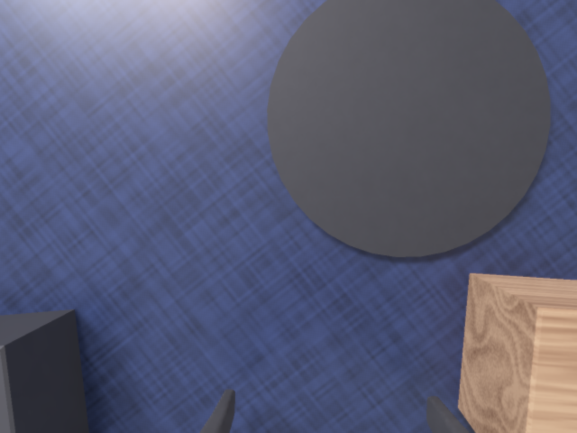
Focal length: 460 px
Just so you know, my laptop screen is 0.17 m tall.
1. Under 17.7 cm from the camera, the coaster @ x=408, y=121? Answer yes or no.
Yes.
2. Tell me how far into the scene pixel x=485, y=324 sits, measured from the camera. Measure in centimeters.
13.9 cm.
